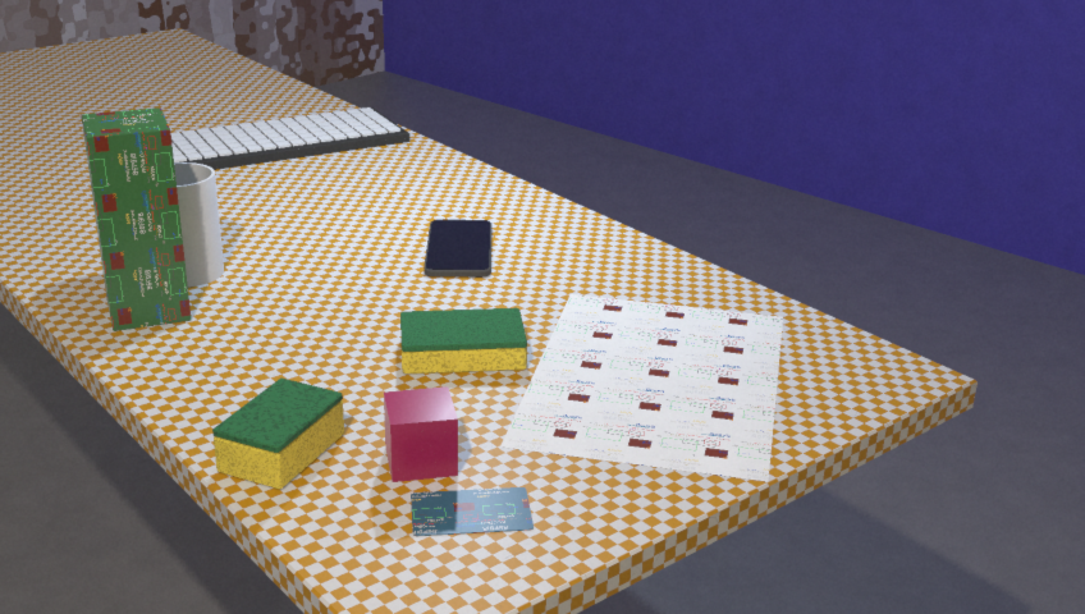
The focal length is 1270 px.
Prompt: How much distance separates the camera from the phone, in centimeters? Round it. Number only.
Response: 134

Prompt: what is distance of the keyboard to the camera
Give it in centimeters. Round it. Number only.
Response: 164

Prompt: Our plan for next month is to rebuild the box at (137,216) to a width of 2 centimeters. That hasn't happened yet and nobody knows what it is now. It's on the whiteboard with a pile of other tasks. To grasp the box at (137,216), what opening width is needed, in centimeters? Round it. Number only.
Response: 7

